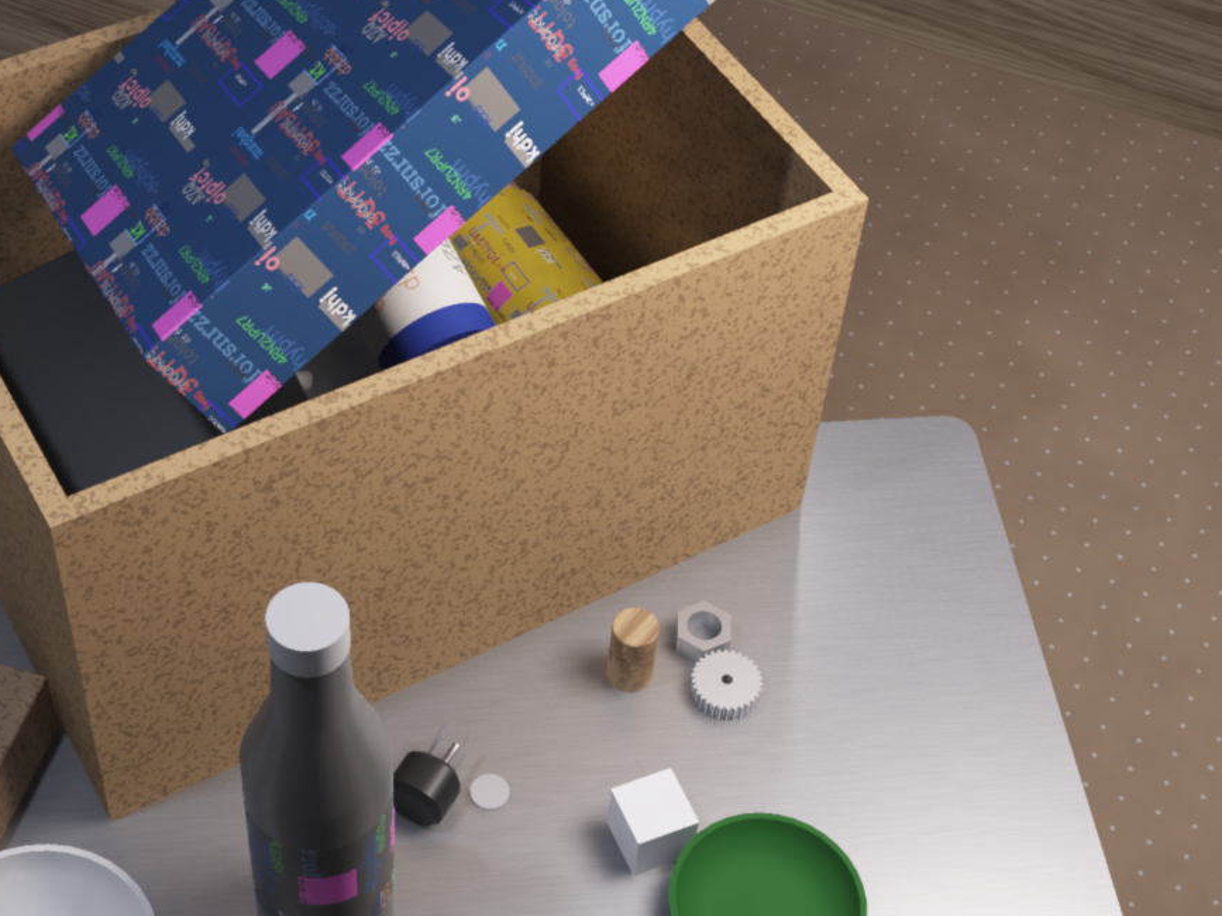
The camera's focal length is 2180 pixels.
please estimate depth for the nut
106.2 cm.
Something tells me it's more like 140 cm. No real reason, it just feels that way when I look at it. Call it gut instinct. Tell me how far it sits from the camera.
Somewhere near 106.2 cm.
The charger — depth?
About 97.3 cm.
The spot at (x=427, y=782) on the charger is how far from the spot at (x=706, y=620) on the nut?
That's roughly 17.1 cm.
